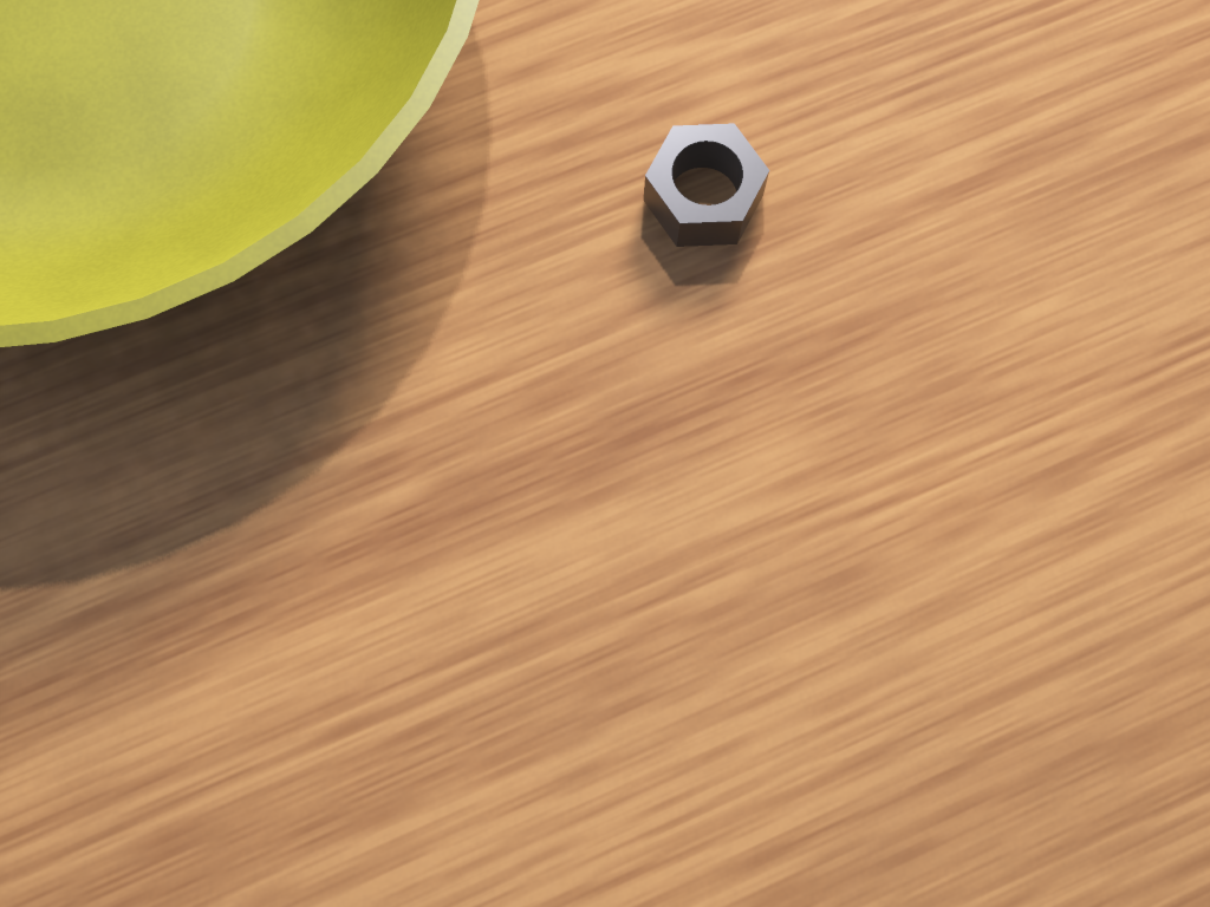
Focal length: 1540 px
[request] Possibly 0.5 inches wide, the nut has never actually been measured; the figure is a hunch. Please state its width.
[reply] 0.7 inches
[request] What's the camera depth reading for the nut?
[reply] 9.2 inches
